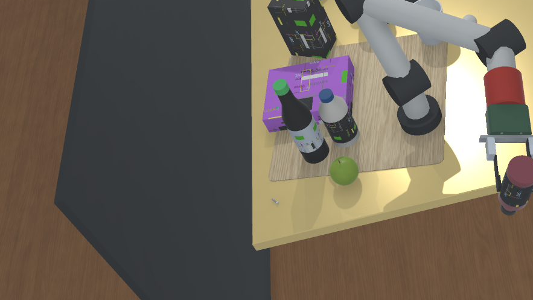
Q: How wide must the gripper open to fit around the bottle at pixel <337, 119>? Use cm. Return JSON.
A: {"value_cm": 6}
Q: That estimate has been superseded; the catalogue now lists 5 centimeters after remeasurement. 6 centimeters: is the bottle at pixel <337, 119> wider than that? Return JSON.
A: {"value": false}
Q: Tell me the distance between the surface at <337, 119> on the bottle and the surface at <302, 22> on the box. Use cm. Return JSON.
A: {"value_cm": 24}
